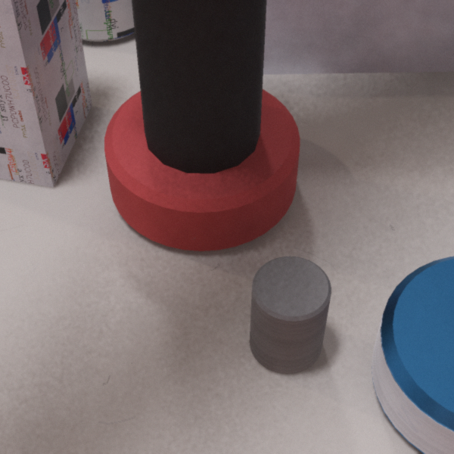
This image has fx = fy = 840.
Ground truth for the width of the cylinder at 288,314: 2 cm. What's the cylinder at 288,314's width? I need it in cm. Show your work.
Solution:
Actual size ≈ 2.0 cm (as stated)
Answer: 2.0 cm
